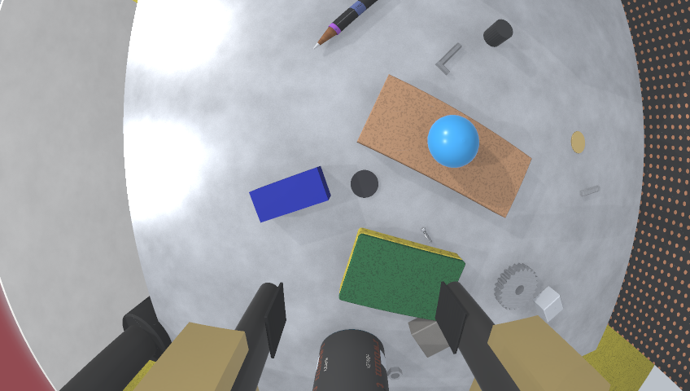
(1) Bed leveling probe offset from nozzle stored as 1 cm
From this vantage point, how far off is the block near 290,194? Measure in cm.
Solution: 22.2
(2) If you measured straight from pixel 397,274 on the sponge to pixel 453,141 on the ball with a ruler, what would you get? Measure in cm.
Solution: 12.7
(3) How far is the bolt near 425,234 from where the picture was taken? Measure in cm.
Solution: 24.4
